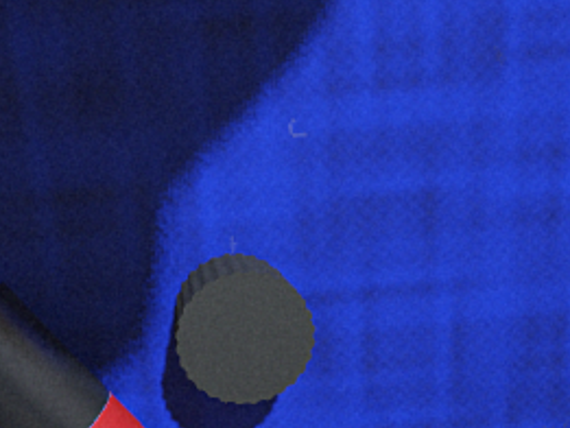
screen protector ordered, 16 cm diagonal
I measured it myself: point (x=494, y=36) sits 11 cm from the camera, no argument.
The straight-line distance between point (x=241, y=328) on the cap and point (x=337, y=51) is 5.1 cm.
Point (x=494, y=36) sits 11 cm from the camera.
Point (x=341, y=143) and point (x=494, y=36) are 3.2 cm apart.
